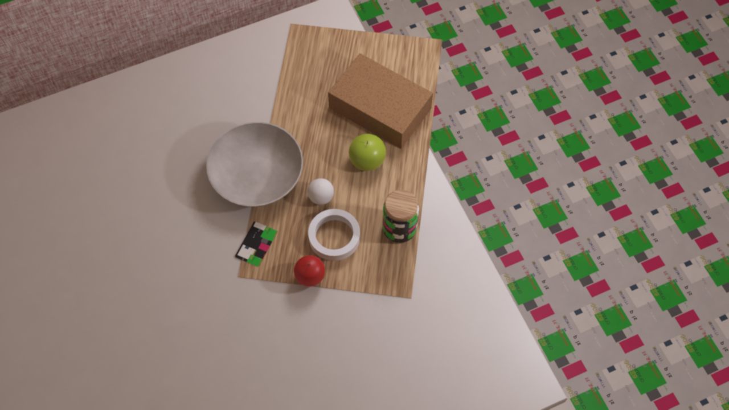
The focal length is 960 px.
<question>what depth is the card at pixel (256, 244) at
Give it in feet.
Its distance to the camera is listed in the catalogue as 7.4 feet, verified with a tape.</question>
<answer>7.4 feet</answer>
